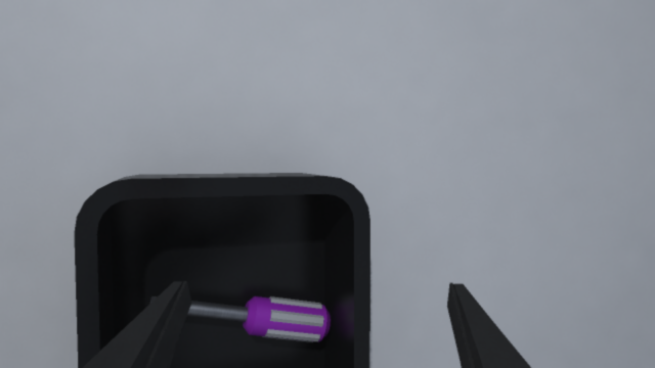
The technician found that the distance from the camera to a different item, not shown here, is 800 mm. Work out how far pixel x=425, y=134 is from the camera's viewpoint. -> 275 mm
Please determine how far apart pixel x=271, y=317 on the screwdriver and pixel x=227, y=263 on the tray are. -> 35 mm
